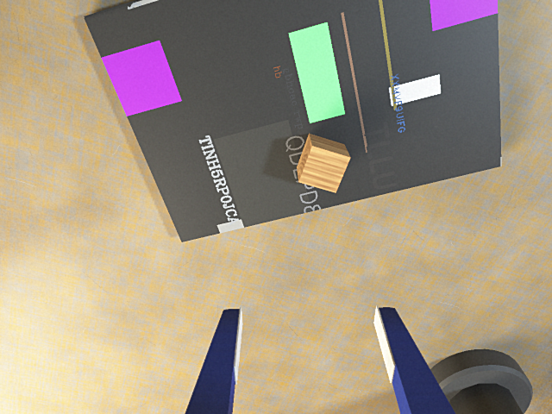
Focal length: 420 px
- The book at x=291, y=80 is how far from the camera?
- 24.4 cm.
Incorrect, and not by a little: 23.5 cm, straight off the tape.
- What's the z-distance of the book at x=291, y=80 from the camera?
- 23.5 cm.
